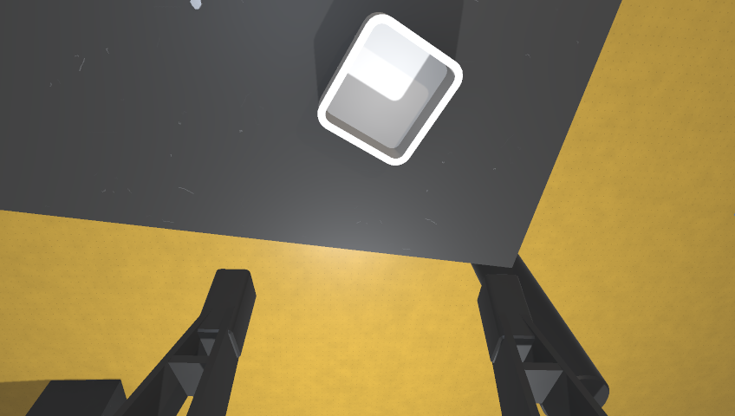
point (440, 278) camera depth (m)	1.546
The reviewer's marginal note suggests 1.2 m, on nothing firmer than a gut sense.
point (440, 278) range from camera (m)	1.546
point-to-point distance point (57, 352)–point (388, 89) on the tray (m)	1.829
